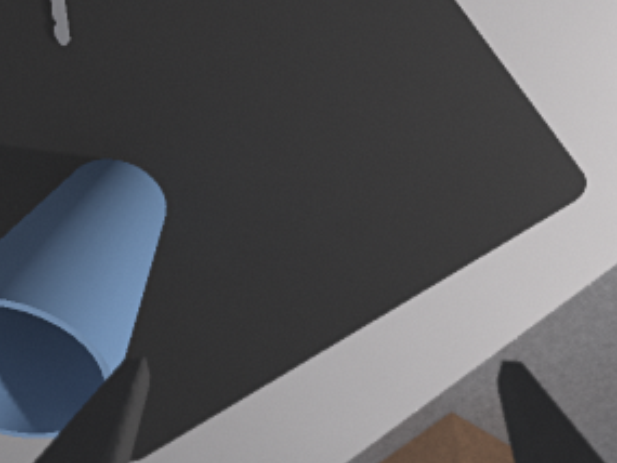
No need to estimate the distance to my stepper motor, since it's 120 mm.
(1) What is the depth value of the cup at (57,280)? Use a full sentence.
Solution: The distance between the lens and the cup at (57,280) is 206 mm.
